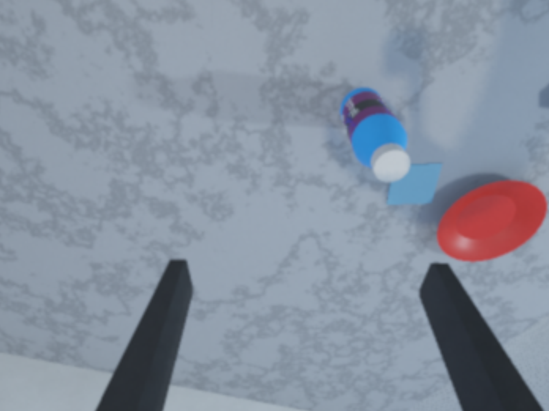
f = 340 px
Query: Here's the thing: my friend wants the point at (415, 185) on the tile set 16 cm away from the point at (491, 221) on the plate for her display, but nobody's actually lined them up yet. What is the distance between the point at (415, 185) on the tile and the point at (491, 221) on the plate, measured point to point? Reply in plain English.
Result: In the real scene, the point at (415, 185) on the tile and the point at (491, 221) on the plate are separated by 13.9 cm, point to point.
